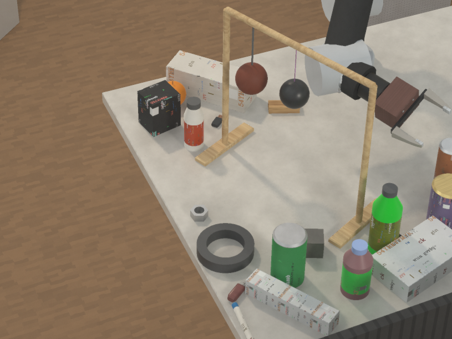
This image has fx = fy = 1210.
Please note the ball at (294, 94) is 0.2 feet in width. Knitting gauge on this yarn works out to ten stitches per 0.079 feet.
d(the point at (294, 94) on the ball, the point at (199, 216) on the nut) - 1.1 feet
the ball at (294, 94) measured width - 0.2 feet
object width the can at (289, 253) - 0.2 feet
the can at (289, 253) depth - 7.8 feet
